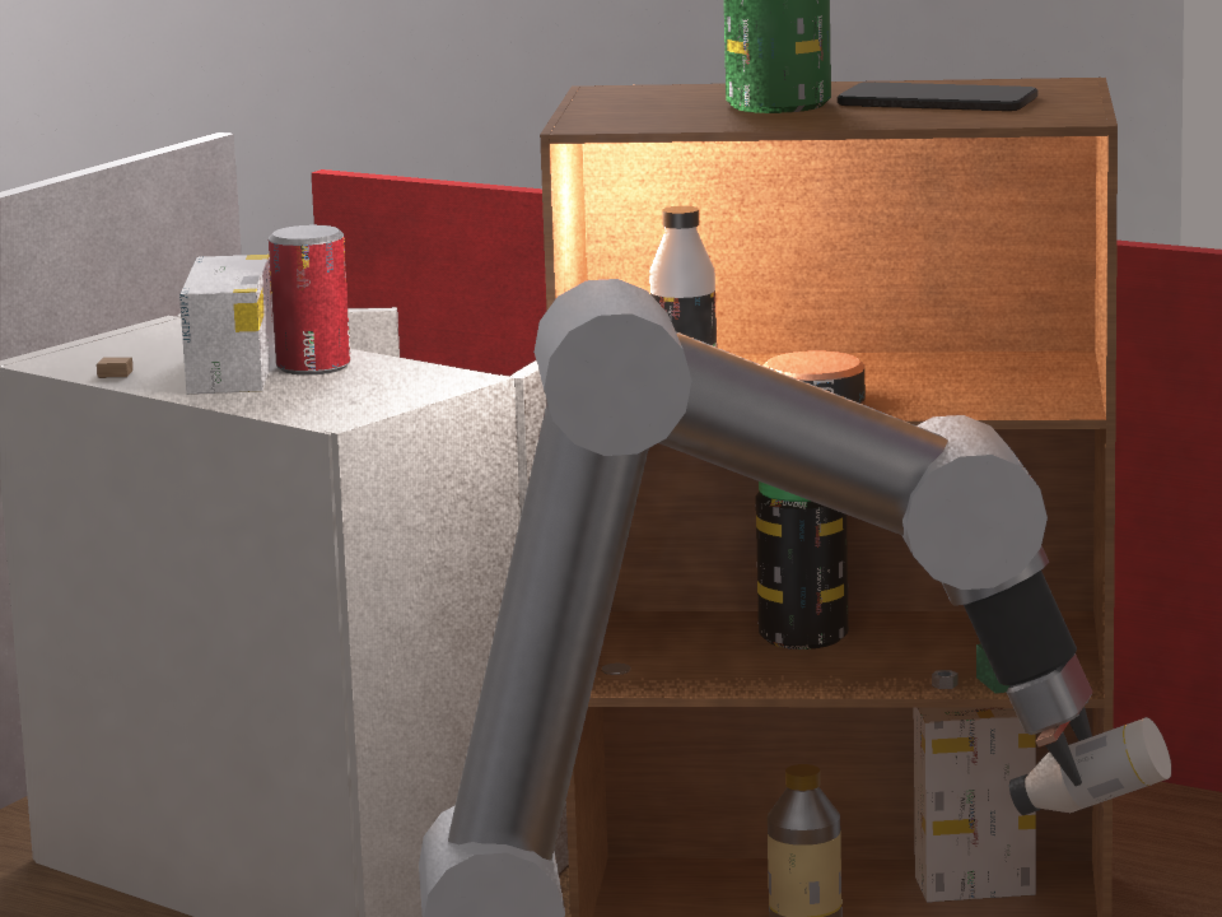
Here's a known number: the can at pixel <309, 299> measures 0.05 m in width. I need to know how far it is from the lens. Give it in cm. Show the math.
Physical span: about 5.0 cm (given)
Edge pixels: (273, 302), (346, 298)
Span in pixels = sqrt((346 - 273)^2 + (302 - 298)^2) = 73 px
Focal length: about 3370 px
Distance = focal length * physical span / span in pixels = 3370 * 5.0 / 73 = 230.8 cm
